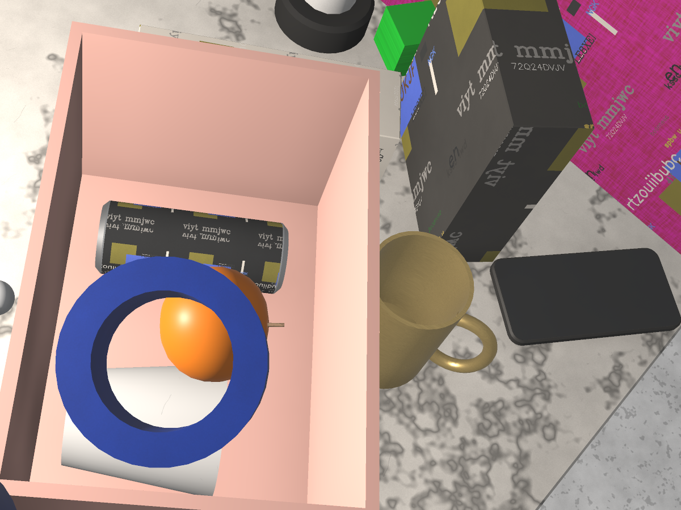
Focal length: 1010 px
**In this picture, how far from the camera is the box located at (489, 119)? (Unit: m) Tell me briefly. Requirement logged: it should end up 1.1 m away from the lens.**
The range from the camera to the box located at (489, 119) is 0.679 m.

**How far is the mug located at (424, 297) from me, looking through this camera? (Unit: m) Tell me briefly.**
The distance from the camera to the mug located at (424, 297) is 0.748 m.

